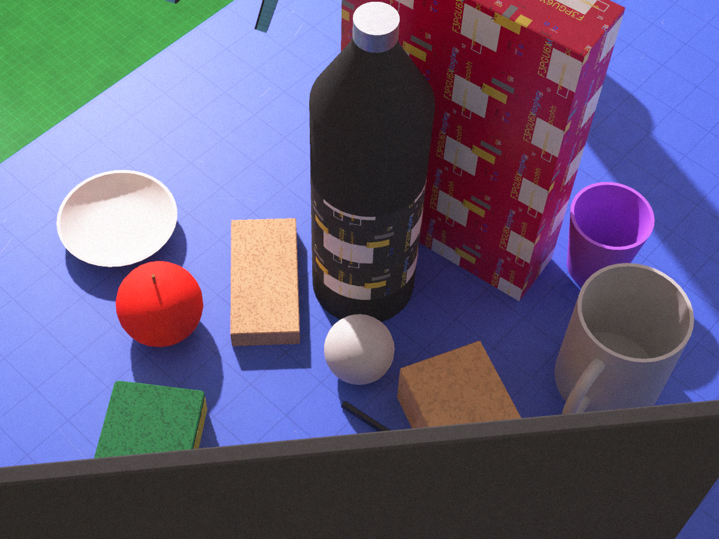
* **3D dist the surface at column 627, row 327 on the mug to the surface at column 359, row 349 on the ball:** 230 millimeters.
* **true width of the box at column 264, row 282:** 56 millimeters.
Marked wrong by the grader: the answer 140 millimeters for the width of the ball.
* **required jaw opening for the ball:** 55 millimeters.
